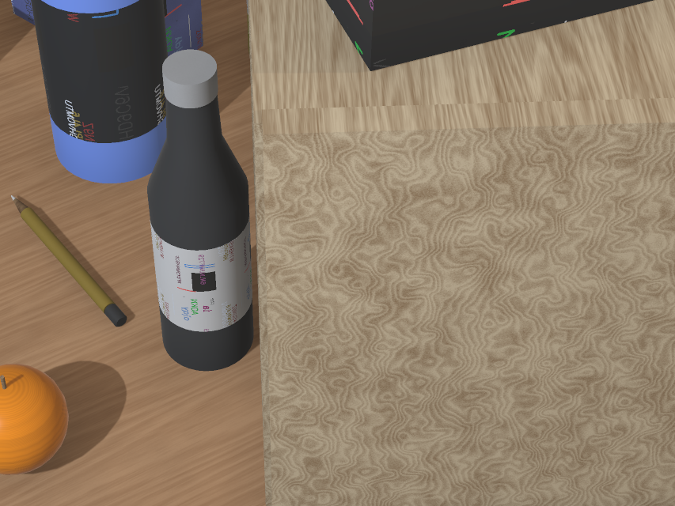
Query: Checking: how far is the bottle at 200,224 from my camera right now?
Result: Around 887 mm
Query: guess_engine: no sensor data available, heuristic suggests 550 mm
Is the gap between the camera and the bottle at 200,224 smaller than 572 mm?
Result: No
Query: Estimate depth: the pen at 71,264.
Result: Around 1036 mm
